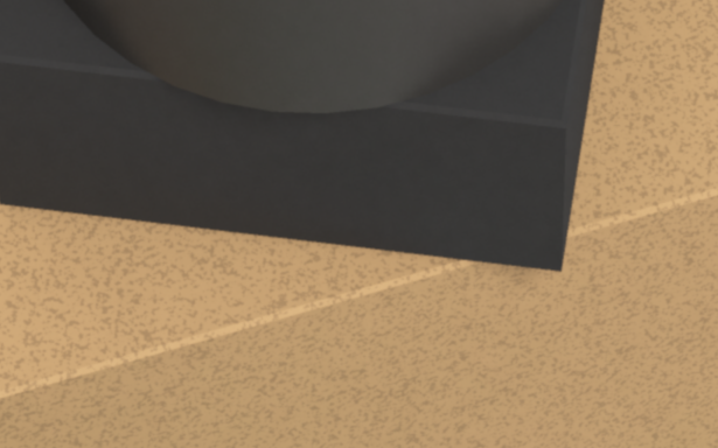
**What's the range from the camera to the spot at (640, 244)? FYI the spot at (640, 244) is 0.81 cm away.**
That 0.81 cm doesn't fit this picture. I'd estimate 0.811 m.

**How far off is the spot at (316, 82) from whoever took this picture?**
0.76 m.

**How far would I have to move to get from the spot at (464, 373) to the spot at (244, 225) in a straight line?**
0.048 m.

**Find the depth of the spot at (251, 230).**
0.801 m.

